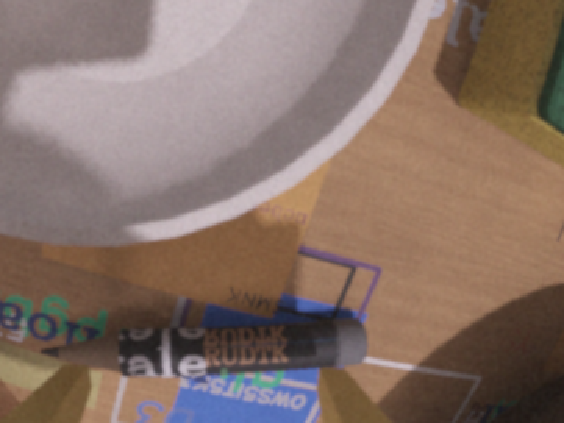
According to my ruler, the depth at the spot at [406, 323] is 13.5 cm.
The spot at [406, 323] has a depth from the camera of 13.5 cm.
